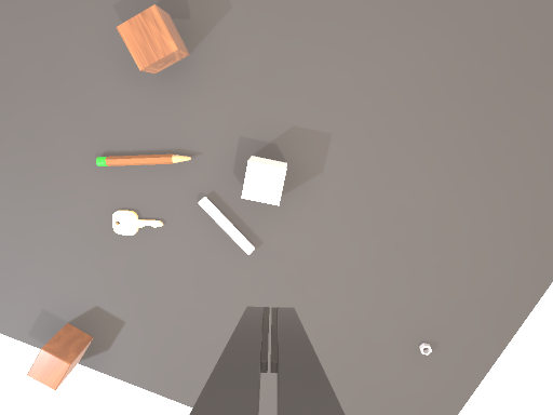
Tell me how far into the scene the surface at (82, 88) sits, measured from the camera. Relative to the camera, the surface at (82, 88) sits at a depth of 12.8 in.
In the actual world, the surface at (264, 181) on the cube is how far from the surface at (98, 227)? Straight-line distance, the surface at (264, 181) on the cube to the surface at (98, 227): 6.7 in.
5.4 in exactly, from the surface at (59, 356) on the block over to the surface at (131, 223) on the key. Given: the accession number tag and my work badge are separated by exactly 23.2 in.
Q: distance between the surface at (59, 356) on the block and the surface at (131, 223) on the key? A string stretched from the surface at (59, 356) on the block to the surface at (131, 223) on the key would measure 5.4 in.
